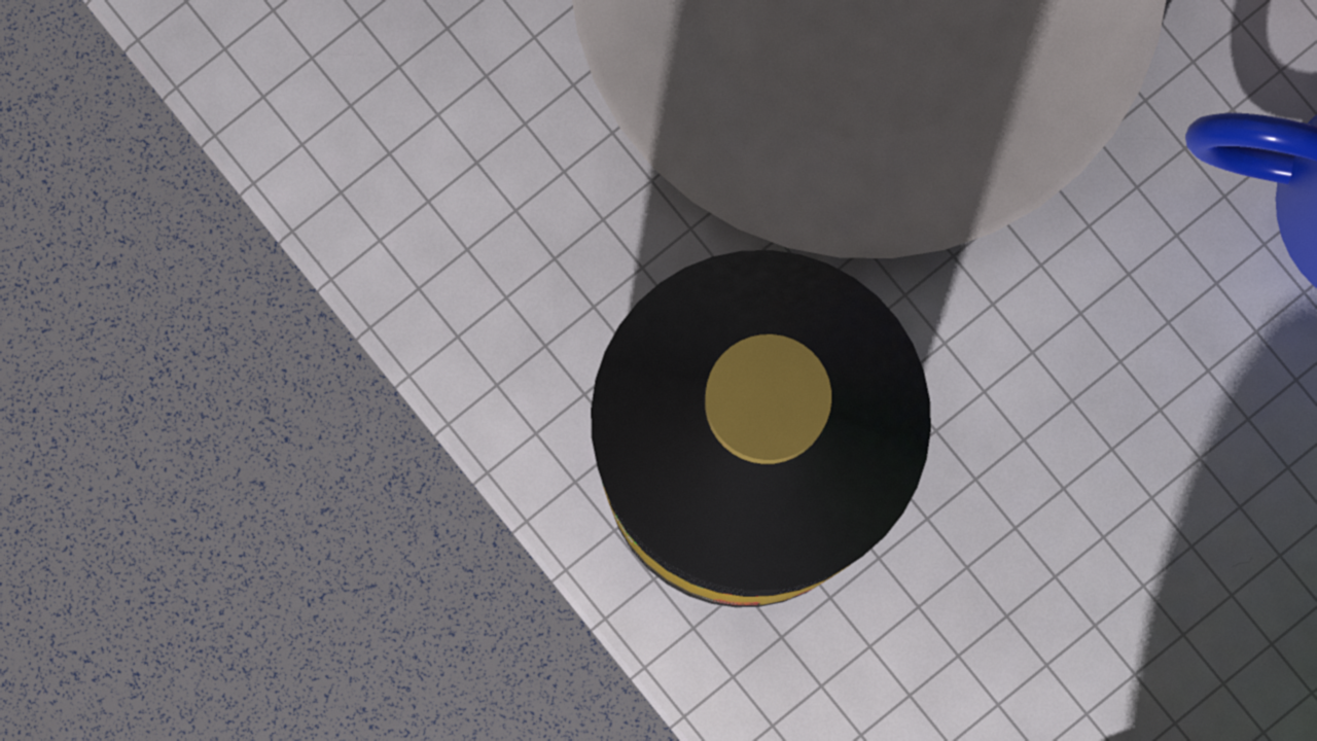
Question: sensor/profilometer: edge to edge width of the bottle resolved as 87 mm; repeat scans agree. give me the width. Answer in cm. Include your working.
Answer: Real size ≈ 8.7 cm (from the question)
No estimate is needed, so the answer is 8.7 cm.
